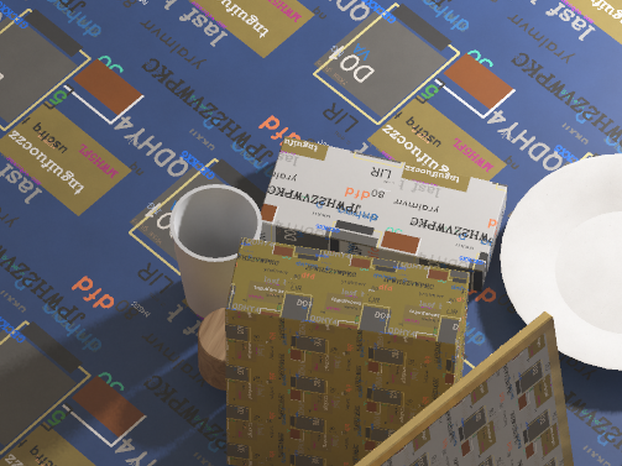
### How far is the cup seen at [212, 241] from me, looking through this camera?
~340 centimeters

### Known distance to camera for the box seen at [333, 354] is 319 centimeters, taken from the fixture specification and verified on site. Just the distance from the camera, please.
319 centimeters

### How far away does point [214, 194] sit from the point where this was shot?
~336 centimeters

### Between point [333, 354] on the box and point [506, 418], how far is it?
~13 centimeters

